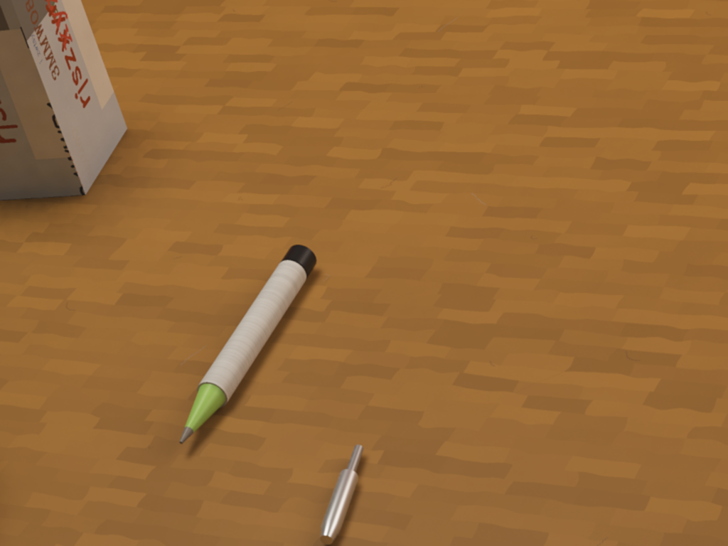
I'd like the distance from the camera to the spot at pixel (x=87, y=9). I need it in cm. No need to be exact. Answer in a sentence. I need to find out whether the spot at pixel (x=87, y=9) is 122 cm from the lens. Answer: Along the camera's viewing axis, the spot at pixel (x=87, y=9) is 133 cm out.
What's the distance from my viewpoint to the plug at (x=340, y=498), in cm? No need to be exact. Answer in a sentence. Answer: The z-distance from the camera to the plug at (x=340, y=498) is 88 cm.
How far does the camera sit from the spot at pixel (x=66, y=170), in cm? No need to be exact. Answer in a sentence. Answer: The depth of the spot at pixel (x=66, y=170) is 114 cm.
